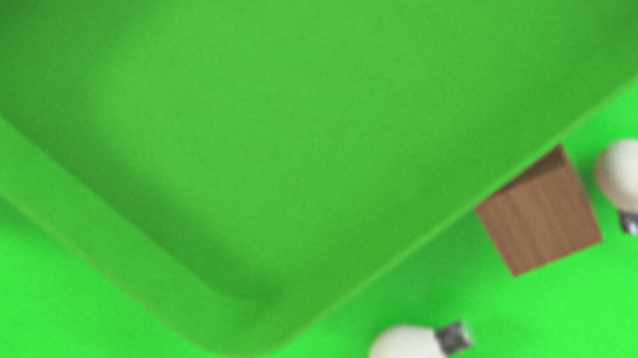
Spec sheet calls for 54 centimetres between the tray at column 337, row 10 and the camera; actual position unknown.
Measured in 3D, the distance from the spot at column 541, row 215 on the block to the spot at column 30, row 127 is 20.7 centimetres.
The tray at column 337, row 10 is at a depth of 35.7 centimetres.
